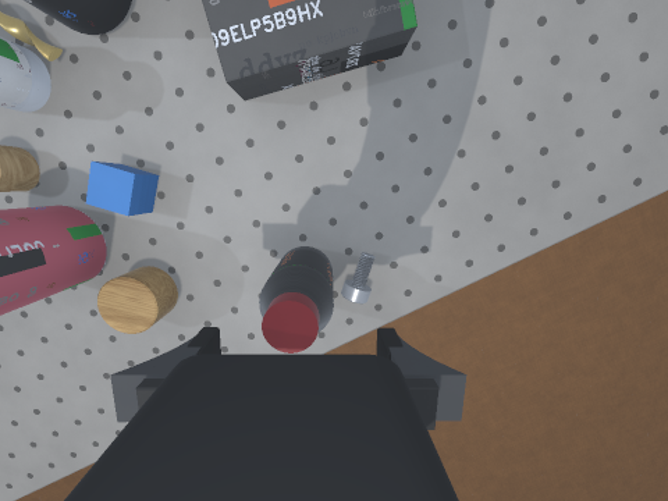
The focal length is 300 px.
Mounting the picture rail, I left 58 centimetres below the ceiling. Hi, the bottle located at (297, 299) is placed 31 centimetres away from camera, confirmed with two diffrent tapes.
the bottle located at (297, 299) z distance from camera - 31 centimetres
